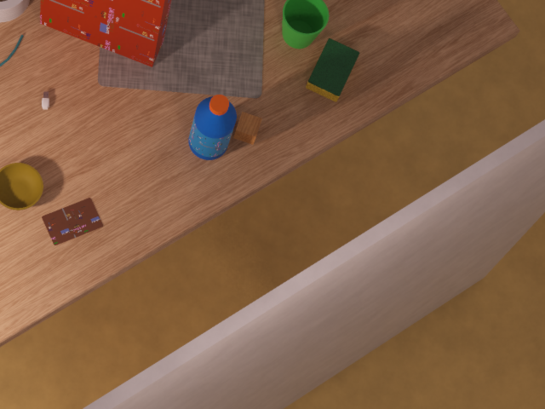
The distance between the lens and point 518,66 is 374 centimetres.
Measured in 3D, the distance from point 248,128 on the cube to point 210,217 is 16 centimetres.
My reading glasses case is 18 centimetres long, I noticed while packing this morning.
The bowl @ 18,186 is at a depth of 260 centimetres.
